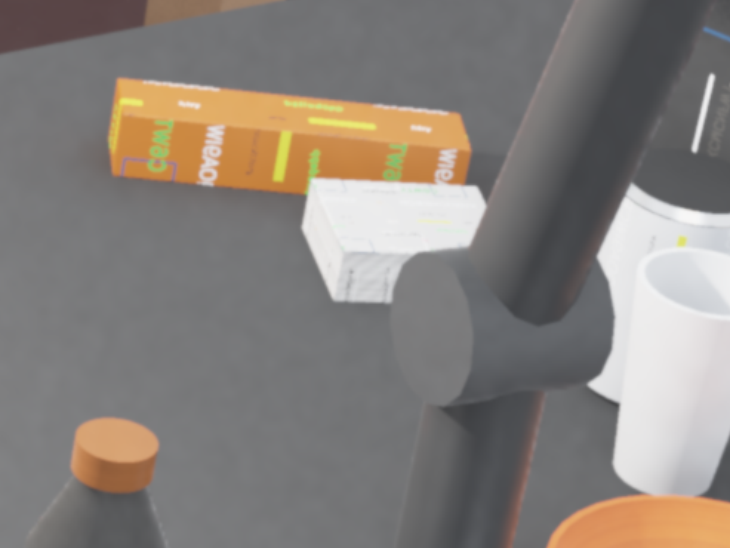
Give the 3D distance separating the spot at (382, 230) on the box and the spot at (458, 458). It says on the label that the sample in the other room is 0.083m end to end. 0.4m
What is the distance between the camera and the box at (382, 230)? 1.79m
